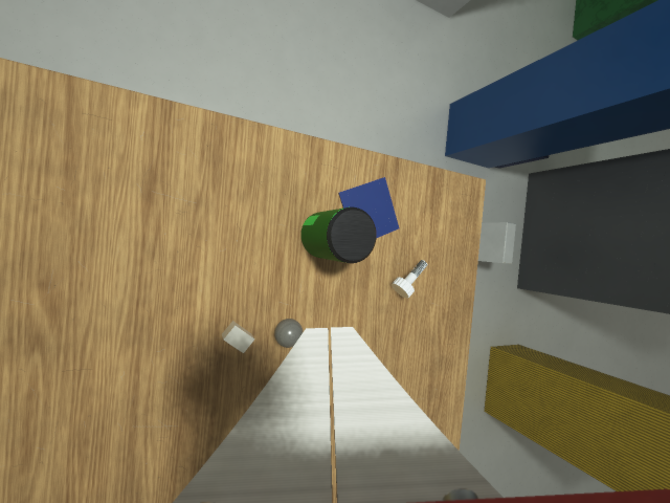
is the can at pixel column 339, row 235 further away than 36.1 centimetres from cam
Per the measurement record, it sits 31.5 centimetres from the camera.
No.

